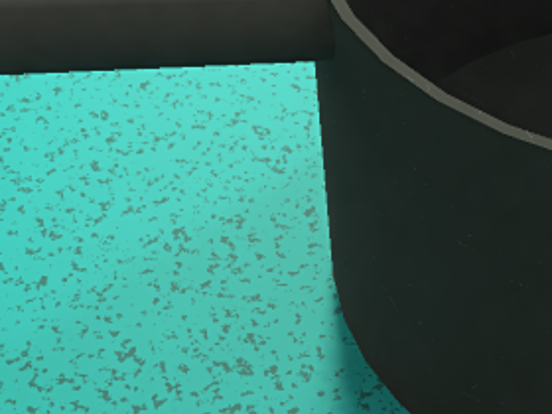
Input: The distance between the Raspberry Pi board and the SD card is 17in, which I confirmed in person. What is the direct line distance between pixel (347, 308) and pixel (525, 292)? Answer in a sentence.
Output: It comes to 3.6in.
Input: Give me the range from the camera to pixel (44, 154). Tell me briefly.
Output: Roughly 23.7in.
